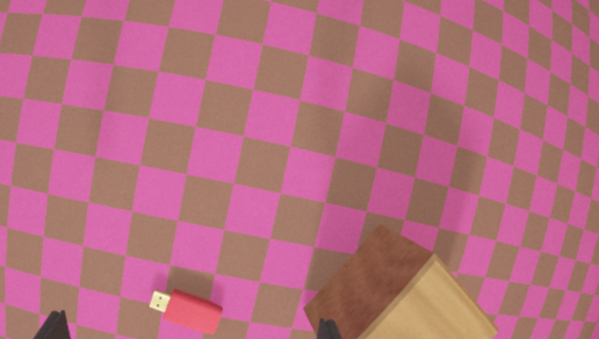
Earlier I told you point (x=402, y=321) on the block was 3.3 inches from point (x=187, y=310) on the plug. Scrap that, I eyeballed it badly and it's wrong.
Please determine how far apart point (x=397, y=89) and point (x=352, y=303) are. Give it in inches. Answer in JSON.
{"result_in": 3.4}
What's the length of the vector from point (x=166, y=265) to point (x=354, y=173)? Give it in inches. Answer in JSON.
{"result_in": 3.3}
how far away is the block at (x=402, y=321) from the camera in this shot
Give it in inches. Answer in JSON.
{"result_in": 4.4}
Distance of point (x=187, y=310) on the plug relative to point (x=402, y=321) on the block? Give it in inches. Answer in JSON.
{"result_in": 3.2}
